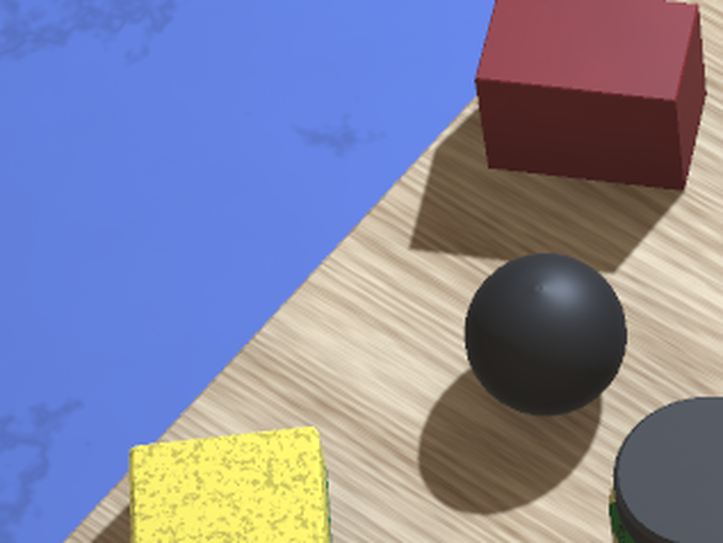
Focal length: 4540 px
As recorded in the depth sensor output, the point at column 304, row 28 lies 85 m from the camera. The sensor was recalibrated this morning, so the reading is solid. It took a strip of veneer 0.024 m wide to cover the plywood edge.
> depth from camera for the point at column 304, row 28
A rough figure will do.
It looks closer to 2.6 m, so I'd double-check that 85 m.
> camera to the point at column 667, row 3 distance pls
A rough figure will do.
approximately 1.7 m
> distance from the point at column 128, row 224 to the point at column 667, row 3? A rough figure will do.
approximately 0.8 m
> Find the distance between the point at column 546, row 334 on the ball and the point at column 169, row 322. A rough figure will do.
approximately 0.8 m
